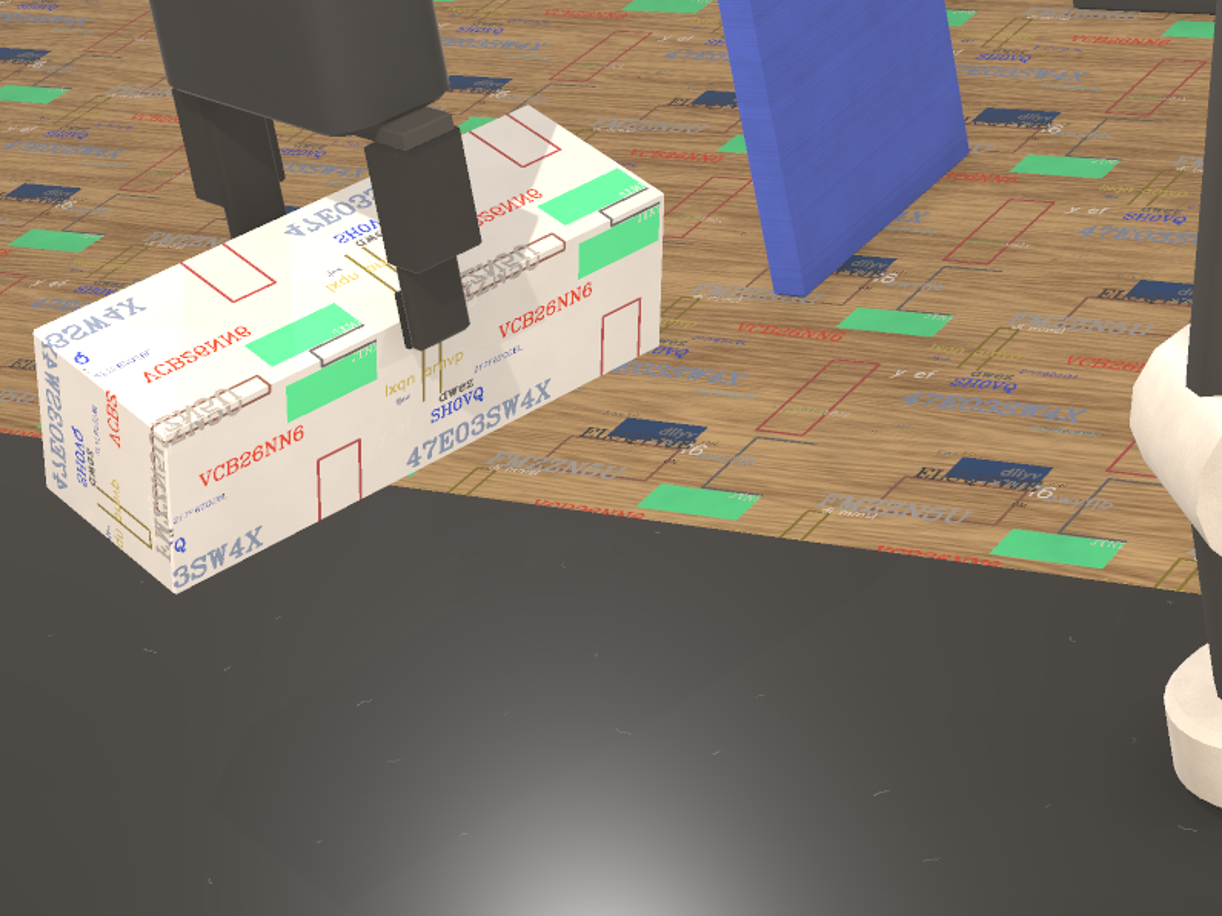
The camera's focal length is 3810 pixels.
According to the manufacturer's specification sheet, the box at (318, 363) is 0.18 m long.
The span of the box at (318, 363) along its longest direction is 0.18 m.
